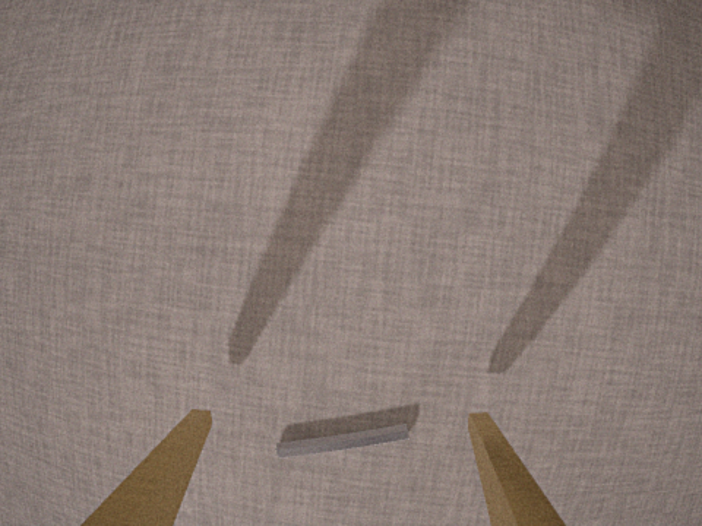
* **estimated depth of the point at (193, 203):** 141 millimetres
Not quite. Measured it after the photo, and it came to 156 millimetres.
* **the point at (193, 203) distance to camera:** 156 millimetres
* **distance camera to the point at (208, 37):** 154 millimetres
